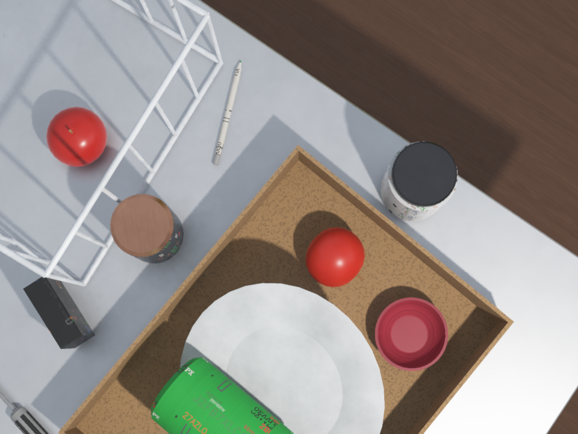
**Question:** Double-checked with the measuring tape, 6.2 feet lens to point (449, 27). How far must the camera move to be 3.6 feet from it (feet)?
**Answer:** 2.6 feet.

